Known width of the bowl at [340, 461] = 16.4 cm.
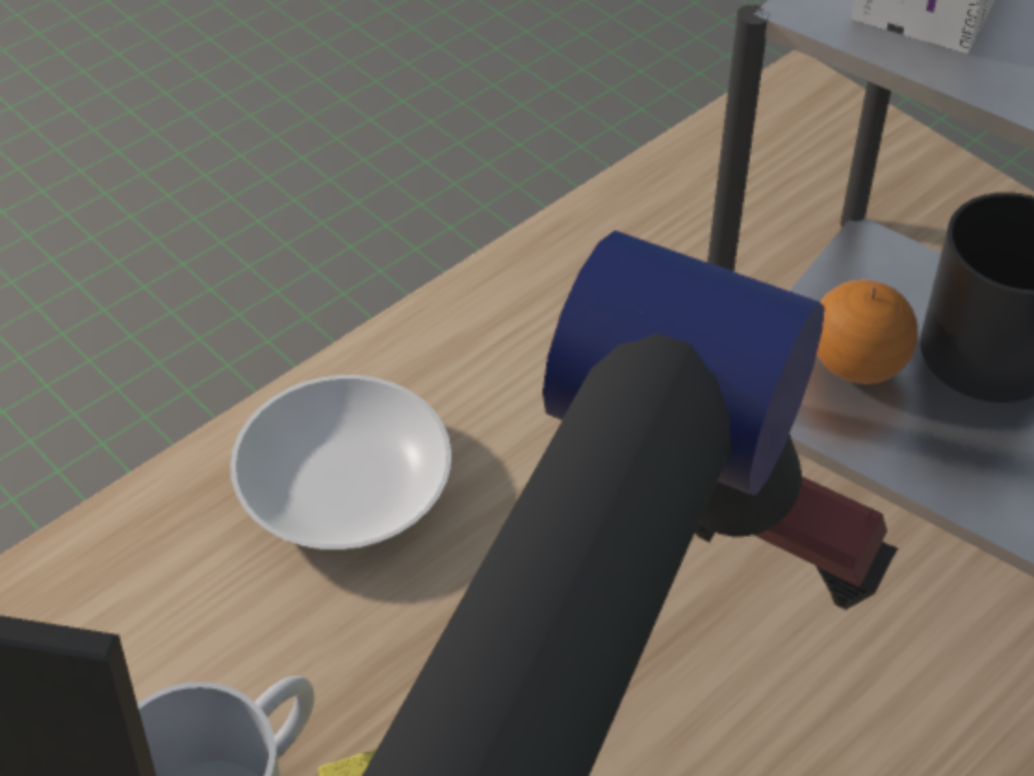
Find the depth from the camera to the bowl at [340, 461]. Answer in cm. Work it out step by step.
Real span ~ 16.4 cm (as stated)
Edges: (231, 462), (450, 462)
Span in the image = 450 - 231 = 219 px
Focal length ~ 1760 px
Depth = focal length * real span / span in the image = 1760 * 16.4 / 219 = 131.8 cm
